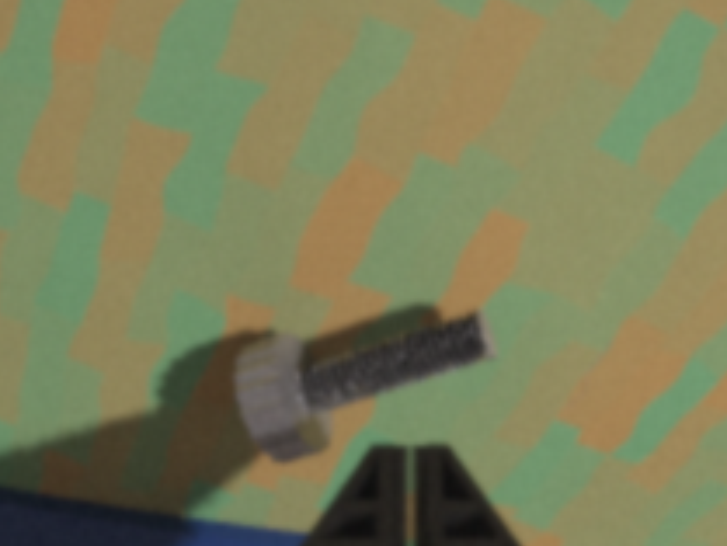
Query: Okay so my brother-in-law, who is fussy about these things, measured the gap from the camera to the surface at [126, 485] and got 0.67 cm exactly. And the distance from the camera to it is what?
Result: Roughly 19.9 cm. The 0.67 cm figure must have the wrong number or unit.
